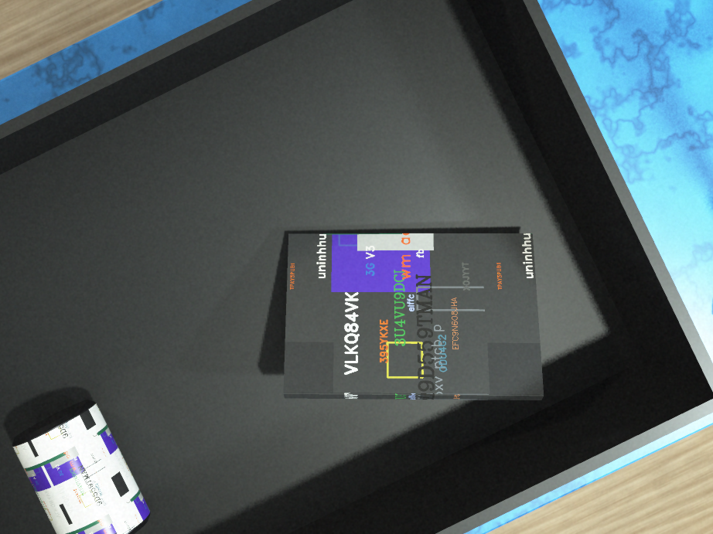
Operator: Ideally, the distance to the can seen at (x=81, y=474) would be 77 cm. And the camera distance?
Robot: 87.8 cm
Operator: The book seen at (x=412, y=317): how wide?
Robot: 14 cm
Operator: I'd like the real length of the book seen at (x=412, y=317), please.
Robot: 20.1 cm
